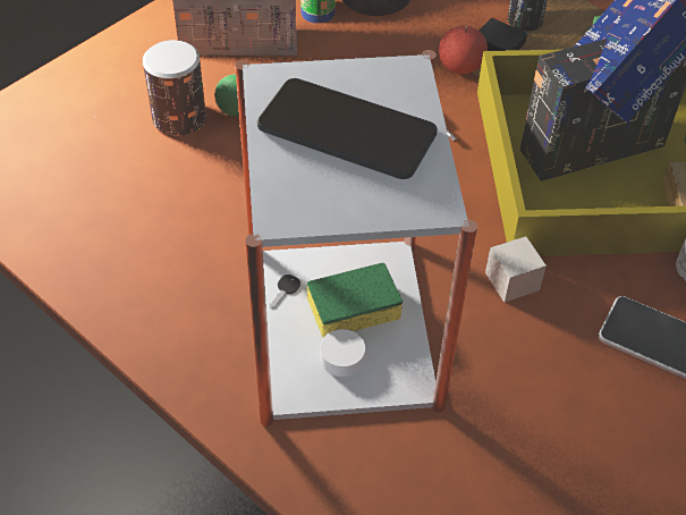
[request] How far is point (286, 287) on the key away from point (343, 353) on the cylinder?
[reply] 12.6 cm
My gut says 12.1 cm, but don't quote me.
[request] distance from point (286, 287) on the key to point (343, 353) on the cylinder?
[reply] 12.6 cm
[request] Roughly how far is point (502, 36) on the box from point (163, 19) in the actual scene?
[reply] 50.6 cm
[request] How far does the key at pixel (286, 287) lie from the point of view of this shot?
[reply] 126.1 cm
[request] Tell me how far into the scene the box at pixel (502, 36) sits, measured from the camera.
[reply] 154.7 cm
